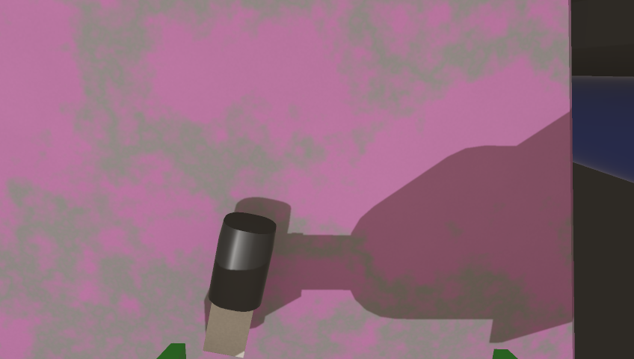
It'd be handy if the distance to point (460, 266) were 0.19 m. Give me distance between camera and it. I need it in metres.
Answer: 0.14
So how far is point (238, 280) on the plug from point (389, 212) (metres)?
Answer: 0.05
